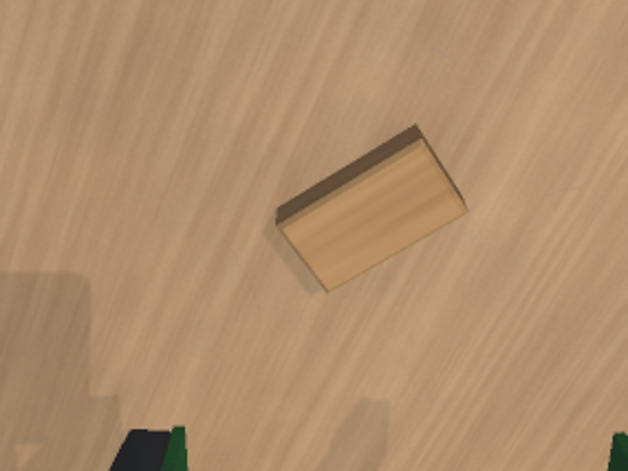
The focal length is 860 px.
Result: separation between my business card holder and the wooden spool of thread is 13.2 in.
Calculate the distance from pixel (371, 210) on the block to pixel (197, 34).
roughly 2.1 in

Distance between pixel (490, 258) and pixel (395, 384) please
Looks like 1.7 in.

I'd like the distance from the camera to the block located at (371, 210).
Roughly 7.5 in from the viewpoint.

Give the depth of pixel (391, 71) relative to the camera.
7.4 in.

